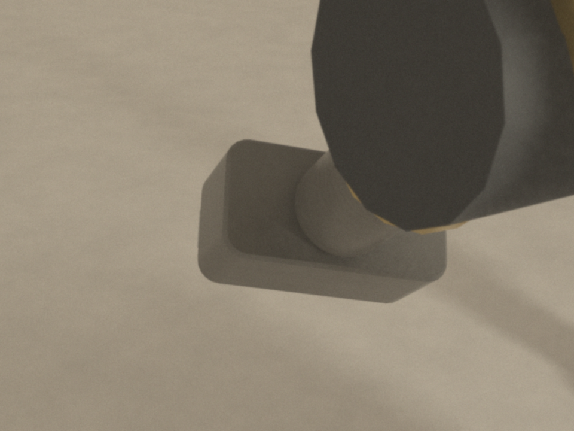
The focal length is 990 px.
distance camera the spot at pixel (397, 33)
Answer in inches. ~10.8 inches.
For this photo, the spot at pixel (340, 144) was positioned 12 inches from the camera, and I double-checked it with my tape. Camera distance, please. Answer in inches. 12 inches.
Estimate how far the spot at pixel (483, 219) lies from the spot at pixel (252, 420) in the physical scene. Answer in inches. ~16.2 inches.
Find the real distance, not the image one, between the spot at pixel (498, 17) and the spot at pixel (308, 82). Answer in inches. ~47.7 inches.
